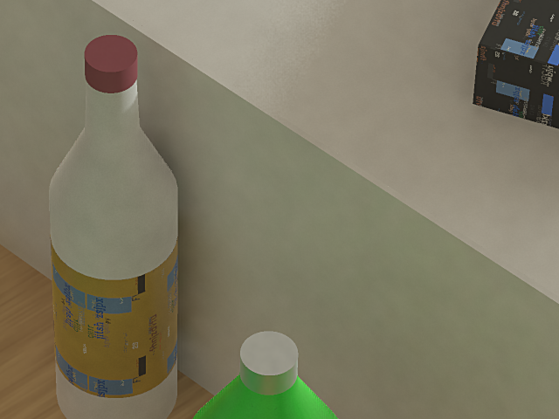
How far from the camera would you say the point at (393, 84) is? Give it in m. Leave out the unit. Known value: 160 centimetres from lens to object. 1.6
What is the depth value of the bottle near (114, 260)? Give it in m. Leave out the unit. 1.65
